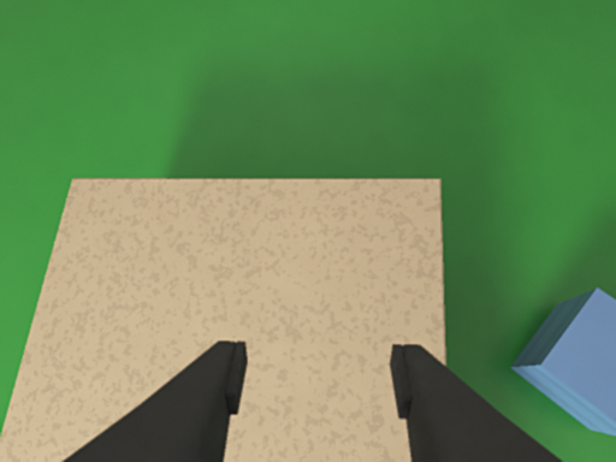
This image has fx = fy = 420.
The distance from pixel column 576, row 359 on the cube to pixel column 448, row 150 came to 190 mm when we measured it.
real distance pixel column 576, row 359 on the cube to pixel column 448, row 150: 190 mm
